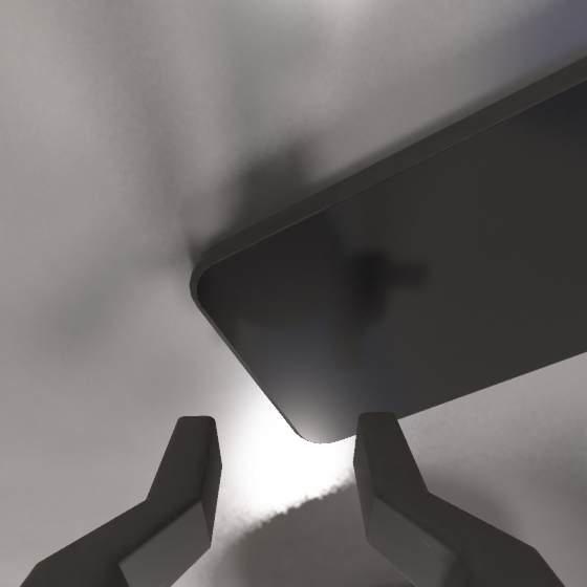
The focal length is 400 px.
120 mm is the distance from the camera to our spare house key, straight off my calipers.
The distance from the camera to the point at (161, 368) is 117 mm.
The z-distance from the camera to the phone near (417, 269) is 94 mm.
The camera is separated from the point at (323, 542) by 172 mm.
